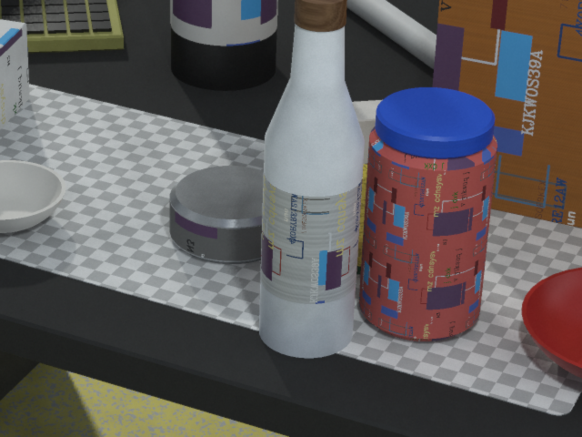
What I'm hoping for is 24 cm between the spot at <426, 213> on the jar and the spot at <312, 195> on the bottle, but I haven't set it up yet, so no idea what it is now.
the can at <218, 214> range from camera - 116 cm
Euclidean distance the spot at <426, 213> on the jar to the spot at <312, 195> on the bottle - 7 cm
